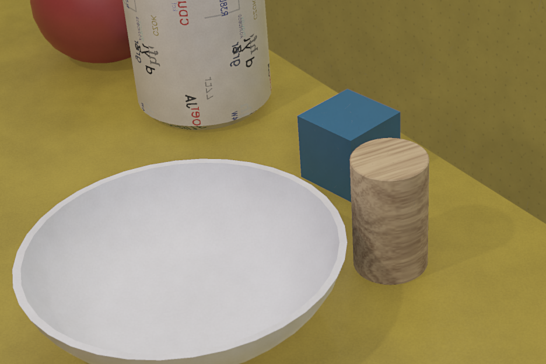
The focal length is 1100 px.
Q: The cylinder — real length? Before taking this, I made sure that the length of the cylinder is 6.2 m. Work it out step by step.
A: 6.2 m can't be right, so I'll go by the picture.
Depth ~ 46.4 cm
Endpoints: (389, 138), (389, 284)
Size in the image = 284 - 138 = 146 px
Actual size = depth * size in the image / focal length = 46.4 * 146 / 1100 = 6.2 cm
